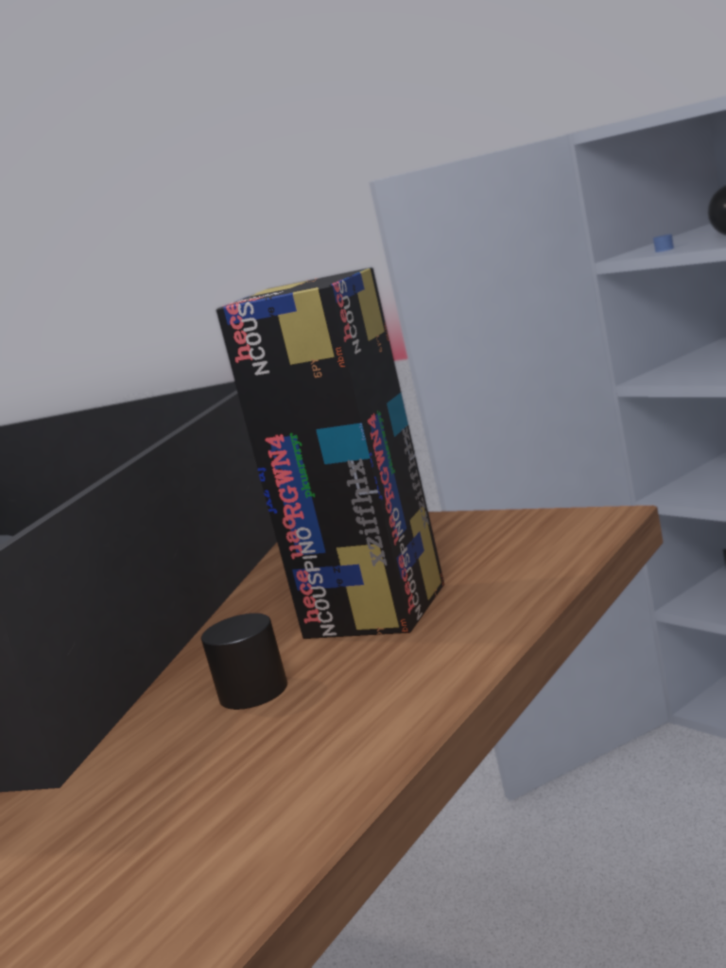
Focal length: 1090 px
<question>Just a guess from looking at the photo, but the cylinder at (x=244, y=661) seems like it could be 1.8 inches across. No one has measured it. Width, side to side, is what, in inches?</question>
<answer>~1.5 inches</answer>
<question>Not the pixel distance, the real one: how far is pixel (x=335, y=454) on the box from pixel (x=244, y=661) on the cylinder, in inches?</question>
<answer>~4.8 inches</answer>
